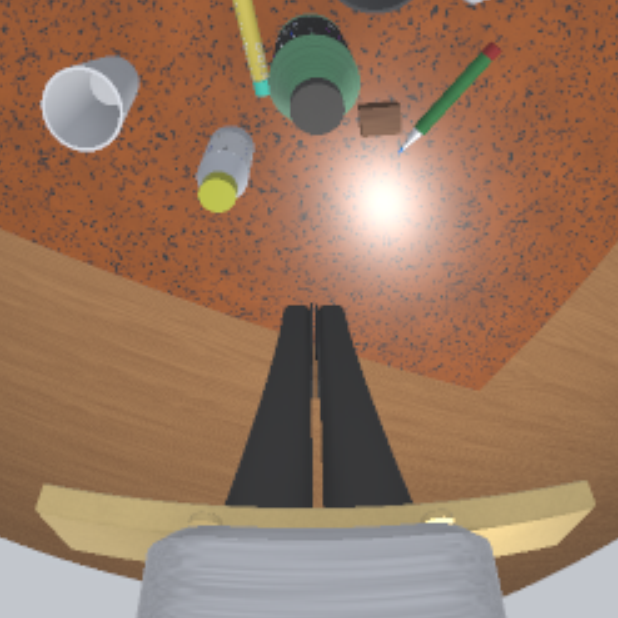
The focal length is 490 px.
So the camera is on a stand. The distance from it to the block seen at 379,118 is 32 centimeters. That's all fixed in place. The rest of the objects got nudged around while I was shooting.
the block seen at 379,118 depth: 32 centimeters
